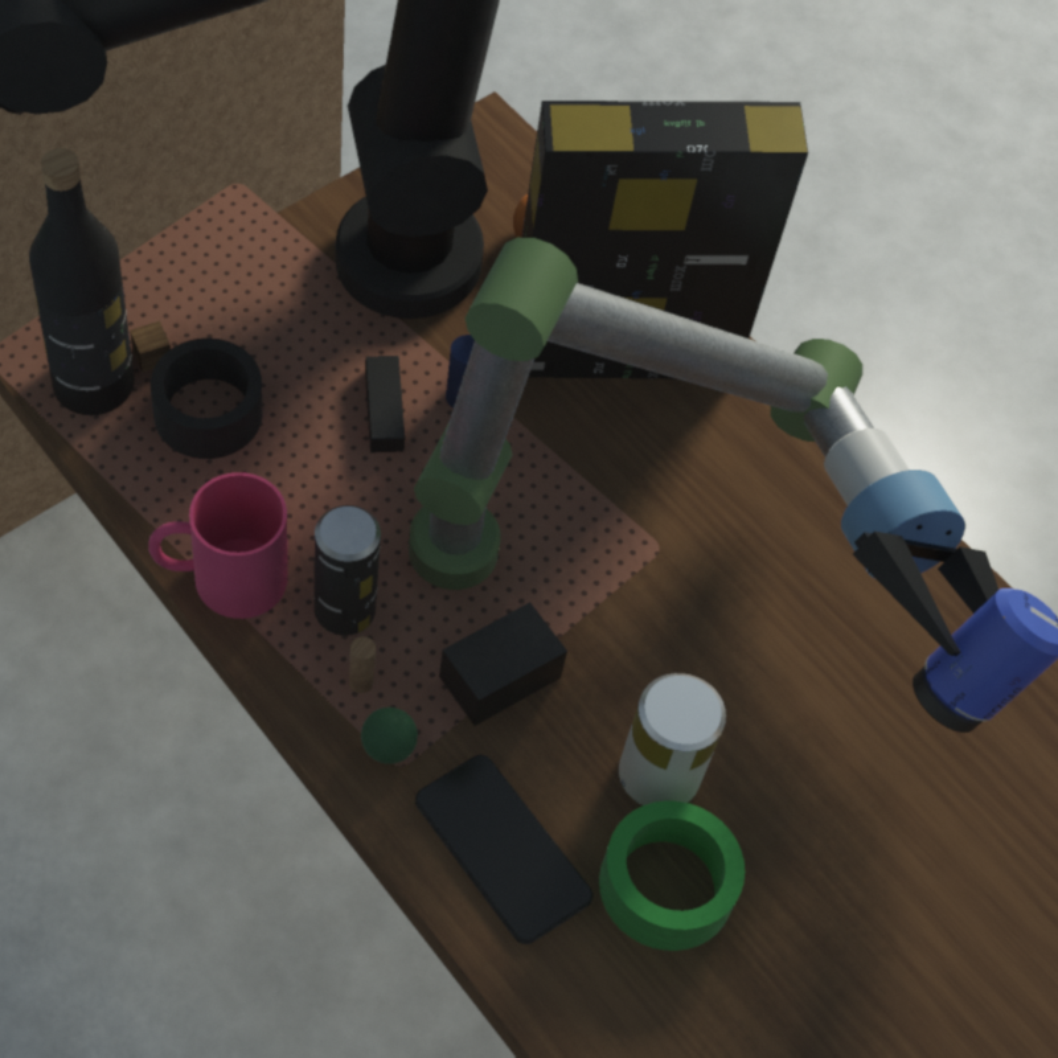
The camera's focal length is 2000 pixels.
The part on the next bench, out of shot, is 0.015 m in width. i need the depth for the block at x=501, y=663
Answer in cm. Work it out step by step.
Physical size: about 9.9 cm
Edges: (450, 692), (555, 634)
Size in pixels = sqrt((555 - 450)^2 + (692 - 634)^2) = 120 px
Depth = focal length * physical size / size in pixels = 2000 * 9.9 / 120 = 165.0 cm
